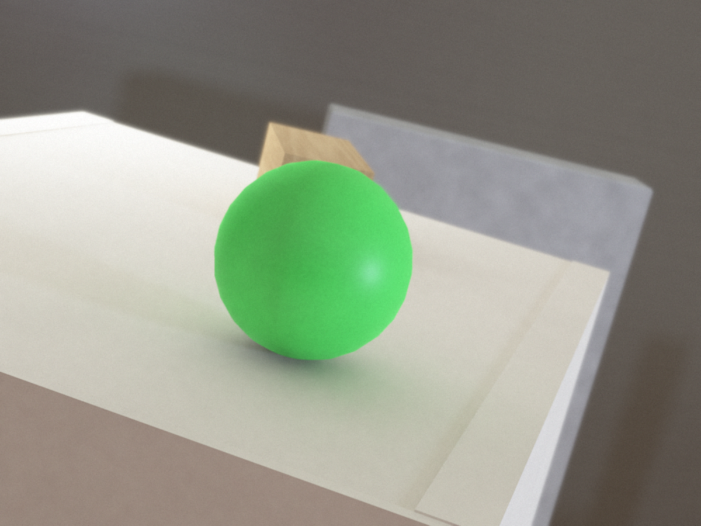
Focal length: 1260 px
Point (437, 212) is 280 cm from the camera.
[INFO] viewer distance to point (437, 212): 280 cm
